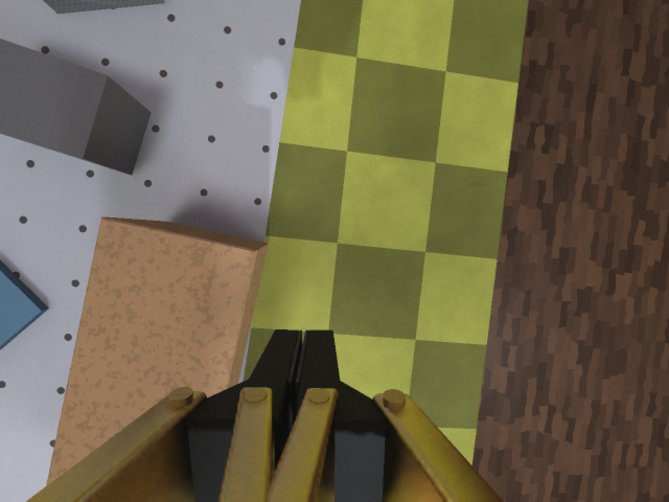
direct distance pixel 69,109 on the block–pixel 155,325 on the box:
107 mm
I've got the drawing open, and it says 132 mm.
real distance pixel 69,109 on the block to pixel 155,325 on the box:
132 mm
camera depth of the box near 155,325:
194 mm
